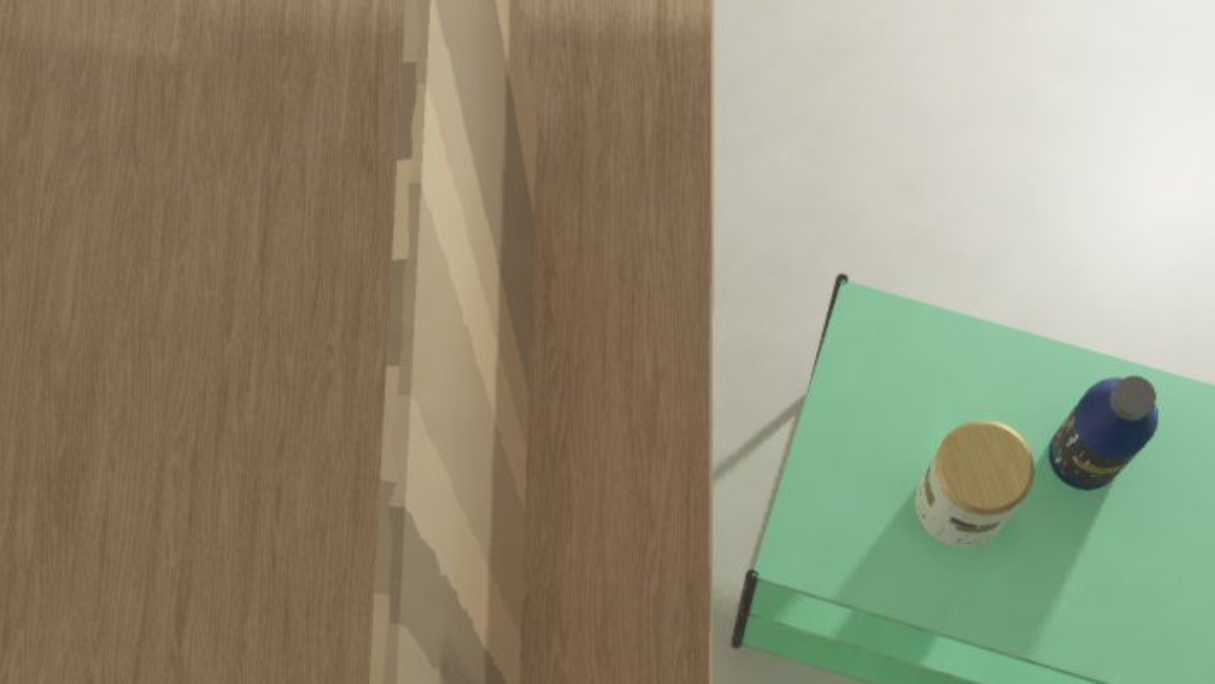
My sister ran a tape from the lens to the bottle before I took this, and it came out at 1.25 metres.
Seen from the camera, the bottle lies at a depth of 1.25 metres.
